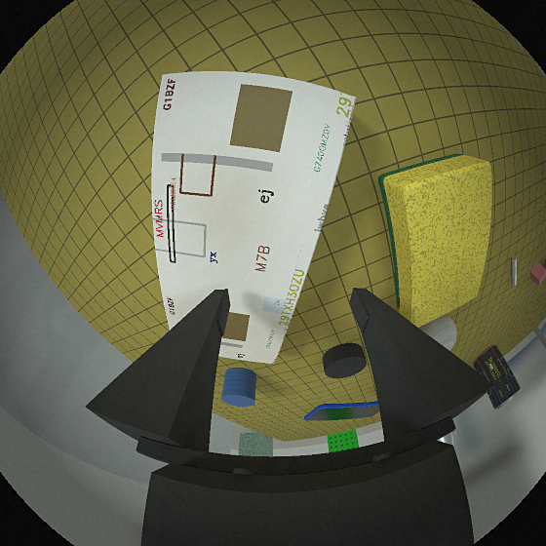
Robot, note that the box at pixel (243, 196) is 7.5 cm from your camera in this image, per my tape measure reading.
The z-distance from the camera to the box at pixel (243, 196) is 7.5 cm.
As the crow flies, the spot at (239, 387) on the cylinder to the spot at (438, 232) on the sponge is 17.7 cm.
